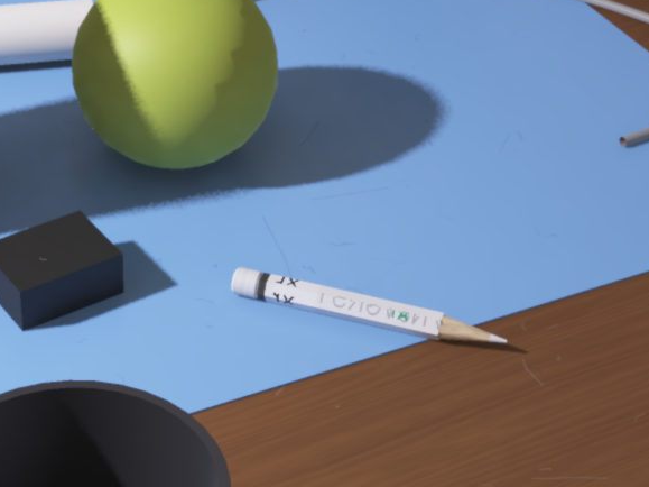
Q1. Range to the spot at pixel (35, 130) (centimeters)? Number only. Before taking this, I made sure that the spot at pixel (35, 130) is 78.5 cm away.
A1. 78.5

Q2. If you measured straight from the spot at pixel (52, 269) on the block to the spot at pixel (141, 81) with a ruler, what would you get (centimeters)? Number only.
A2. 9.3

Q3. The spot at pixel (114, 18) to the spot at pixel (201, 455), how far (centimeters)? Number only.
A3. 27.4

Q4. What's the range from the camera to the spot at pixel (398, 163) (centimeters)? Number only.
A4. 77.9

